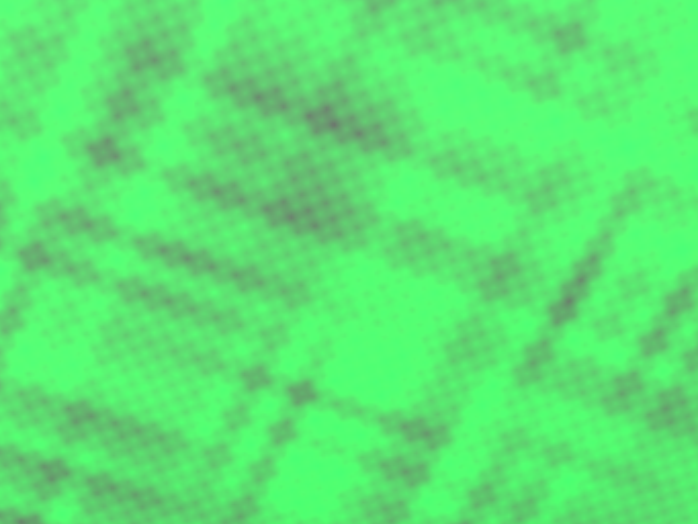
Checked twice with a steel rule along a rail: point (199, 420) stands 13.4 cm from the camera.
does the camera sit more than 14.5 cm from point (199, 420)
No
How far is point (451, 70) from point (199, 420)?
3.8 cm
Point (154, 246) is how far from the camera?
12.6 cm
